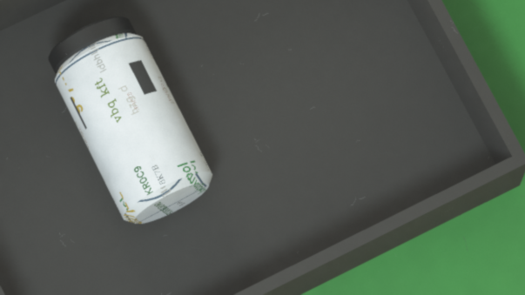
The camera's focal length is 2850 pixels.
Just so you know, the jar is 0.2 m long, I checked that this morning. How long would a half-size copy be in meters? It works out to 0.1 m.
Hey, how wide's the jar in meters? 0.09 m wide.
